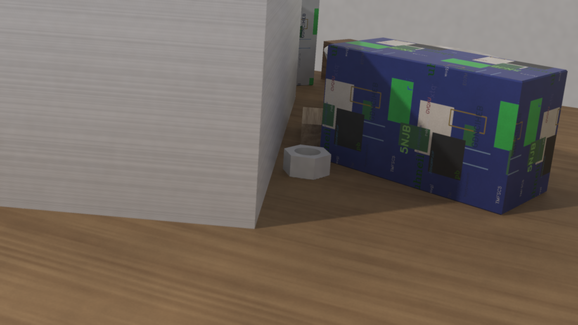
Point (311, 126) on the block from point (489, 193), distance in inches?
Approx. 5.7in

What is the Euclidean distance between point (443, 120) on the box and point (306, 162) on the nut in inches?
Approx. 3.3in

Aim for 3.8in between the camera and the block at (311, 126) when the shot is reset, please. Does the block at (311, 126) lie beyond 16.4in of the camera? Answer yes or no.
Yes

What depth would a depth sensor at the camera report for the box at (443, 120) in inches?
Approx. 17.4in

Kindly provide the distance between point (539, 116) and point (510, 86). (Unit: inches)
Approx. 1.5in

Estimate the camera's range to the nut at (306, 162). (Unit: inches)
Approx. 18.3in

